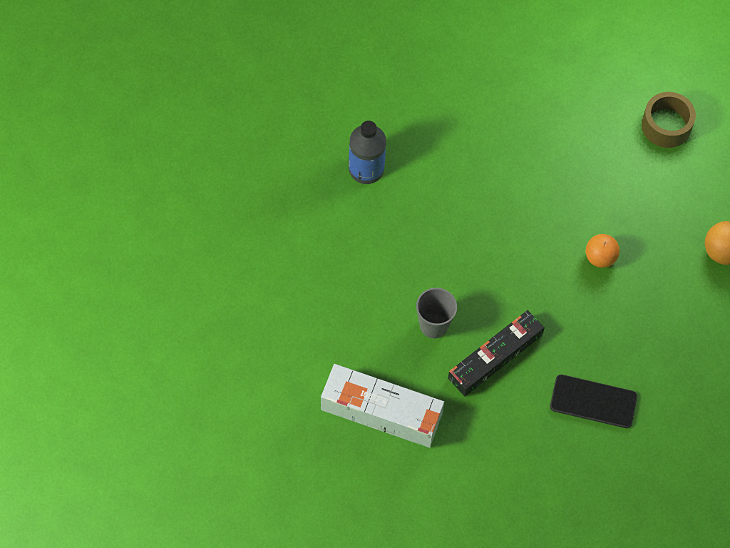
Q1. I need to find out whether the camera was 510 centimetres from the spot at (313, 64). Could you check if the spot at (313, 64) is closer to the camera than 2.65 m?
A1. no

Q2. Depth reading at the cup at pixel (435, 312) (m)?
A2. 3.63 m

